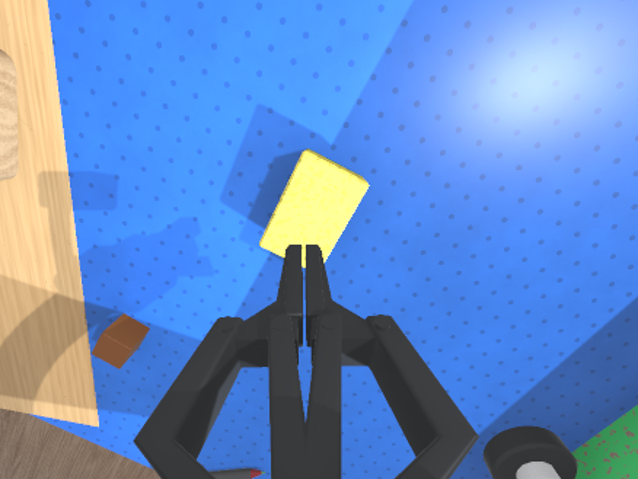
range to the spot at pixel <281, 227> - 22.7 cm
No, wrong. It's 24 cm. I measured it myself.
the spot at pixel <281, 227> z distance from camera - 24 cm
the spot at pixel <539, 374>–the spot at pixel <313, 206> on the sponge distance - 33 cm
